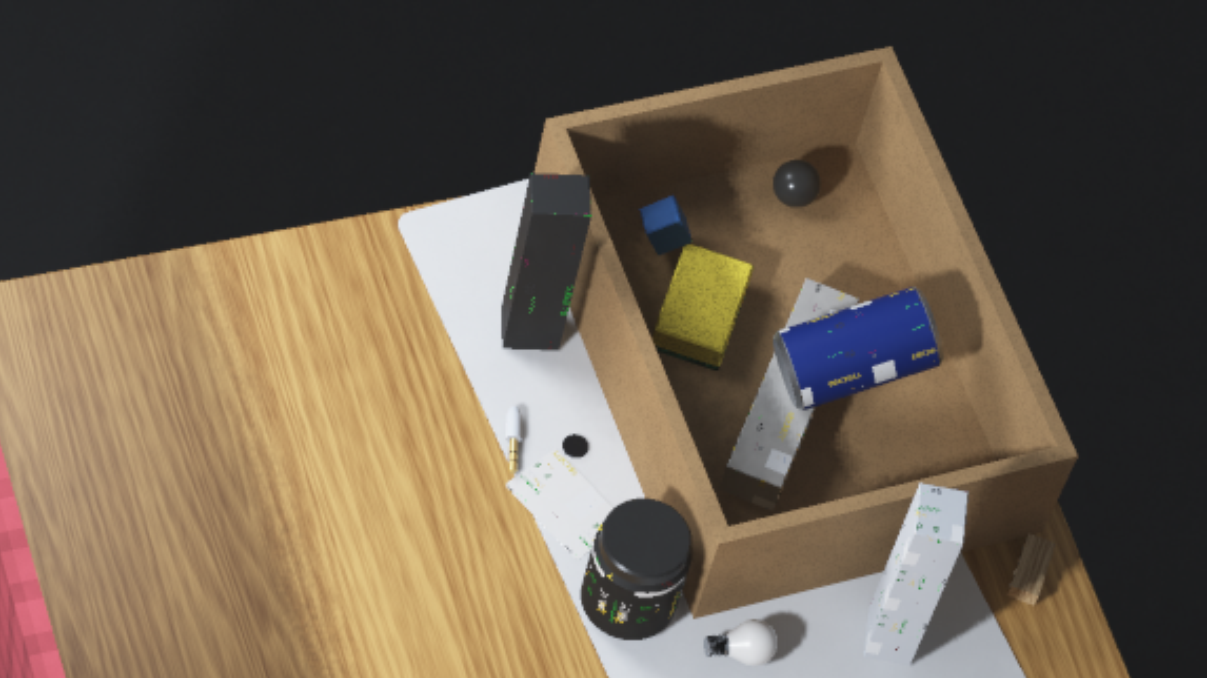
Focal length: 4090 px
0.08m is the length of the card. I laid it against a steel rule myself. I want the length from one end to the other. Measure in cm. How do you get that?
True size = 8.0 cm (as stated)
Answer: 8.0 cm
